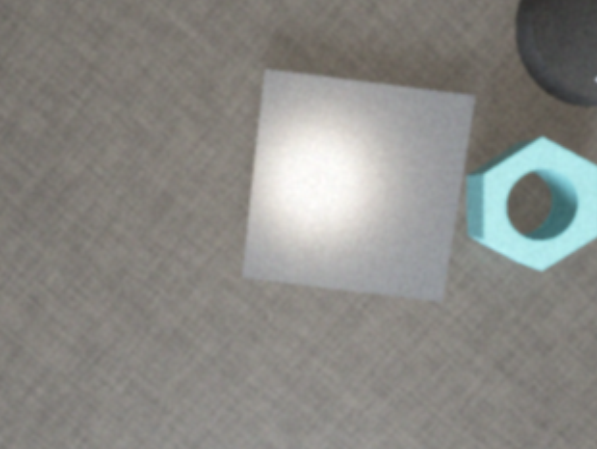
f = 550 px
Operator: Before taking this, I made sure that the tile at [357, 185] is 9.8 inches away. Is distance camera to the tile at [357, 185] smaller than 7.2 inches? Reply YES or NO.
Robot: NO
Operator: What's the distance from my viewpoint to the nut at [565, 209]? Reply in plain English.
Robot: That's 9.6 inches.
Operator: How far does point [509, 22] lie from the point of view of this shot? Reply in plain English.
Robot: 9.9 inches from the camera.
